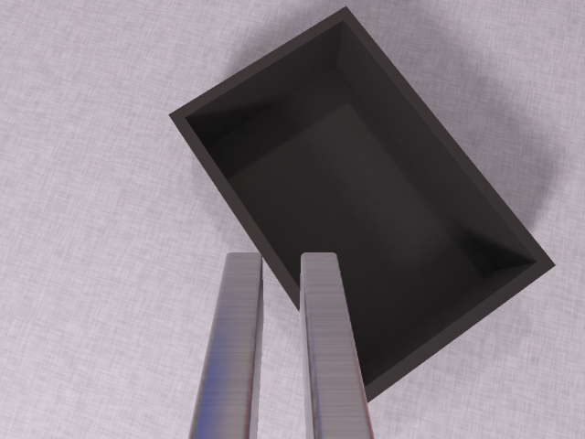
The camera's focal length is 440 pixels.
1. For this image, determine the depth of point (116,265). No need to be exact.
around 33 cm
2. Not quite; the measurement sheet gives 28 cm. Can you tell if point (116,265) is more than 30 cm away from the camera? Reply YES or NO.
NO
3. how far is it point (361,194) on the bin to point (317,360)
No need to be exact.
around 22 cm
